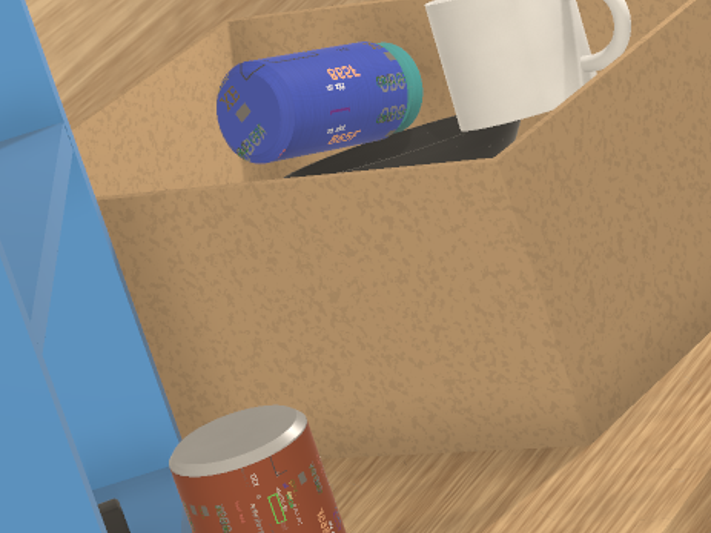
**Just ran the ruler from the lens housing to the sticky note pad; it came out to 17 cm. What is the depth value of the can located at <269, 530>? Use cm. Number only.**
217

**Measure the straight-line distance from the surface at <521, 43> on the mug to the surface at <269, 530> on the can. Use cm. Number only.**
42

